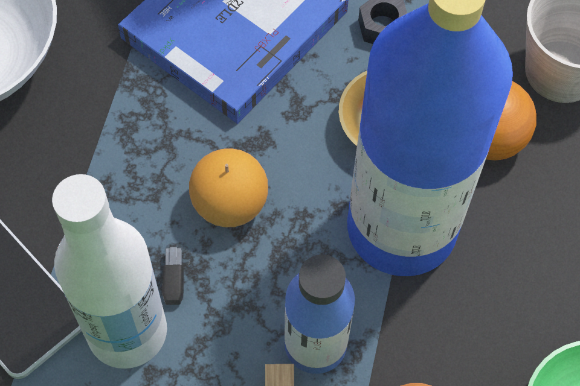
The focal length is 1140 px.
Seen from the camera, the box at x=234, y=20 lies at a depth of 0.95 m.
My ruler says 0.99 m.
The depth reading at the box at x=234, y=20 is 0.99 m.
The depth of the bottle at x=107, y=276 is 0.73 m.
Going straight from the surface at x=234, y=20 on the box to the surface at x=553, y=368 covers 0.4 m.
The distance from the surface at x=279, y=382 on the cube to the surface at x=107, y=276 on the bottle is 0.18 m.
